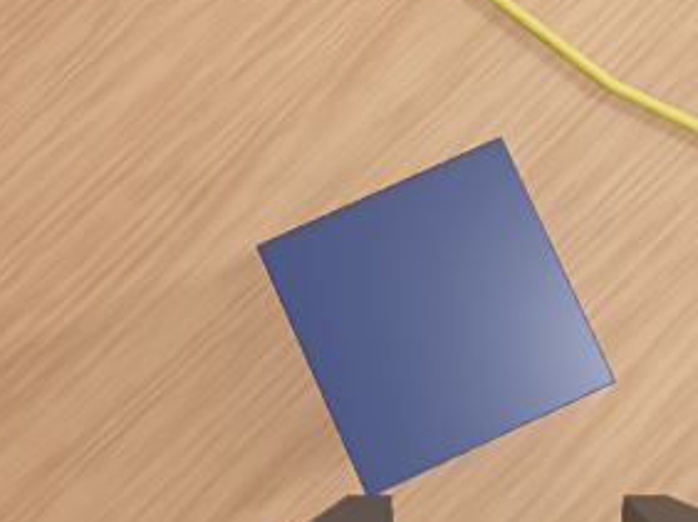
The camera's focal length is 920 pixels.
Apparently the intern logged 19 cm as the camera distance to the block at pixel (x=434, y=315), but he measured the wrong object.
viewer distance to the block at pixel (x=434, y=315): 17 cm
